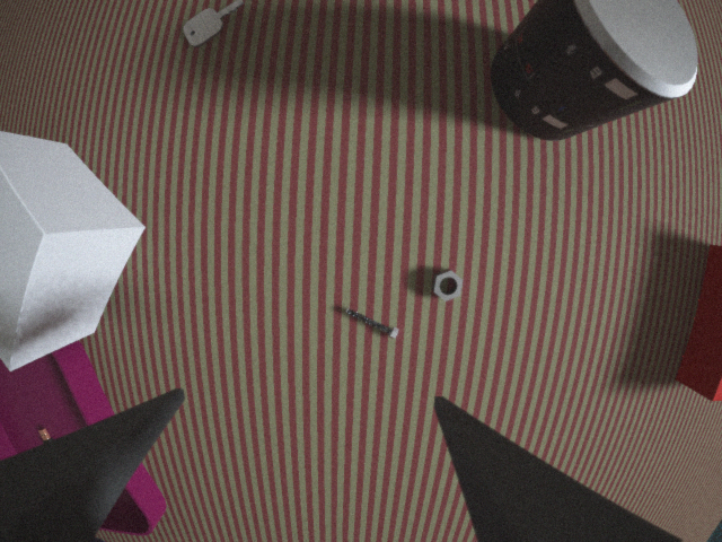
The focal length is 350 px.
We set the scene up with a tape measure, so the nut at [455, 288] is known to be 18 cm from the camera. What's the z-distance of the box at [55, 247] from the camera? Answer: 11.5 cm.
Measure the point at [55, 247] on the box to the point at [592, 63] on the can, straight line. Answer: 22.7 cm.
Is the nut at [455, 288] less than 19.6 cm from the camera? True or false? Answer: True.
